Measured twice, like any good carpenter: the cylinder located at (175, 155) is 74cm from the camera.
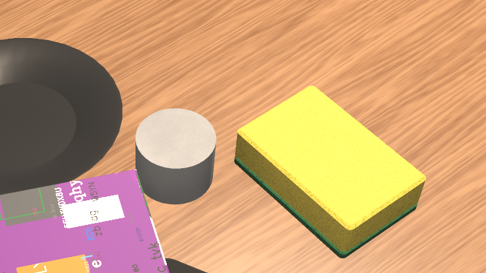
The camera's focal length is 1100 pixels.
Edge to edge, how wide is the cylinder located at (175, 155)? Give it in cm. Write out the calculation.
Distance from the camera ≈ 74.0 cm (from the question)
Edges: (135, 156), (214, 156)
Size in the image = 214 − 135 = 79 px
True size = distance from the camera × size in the image ÷ focal length = 74.0 × 79 ÷ 1100 = 5.3 cm
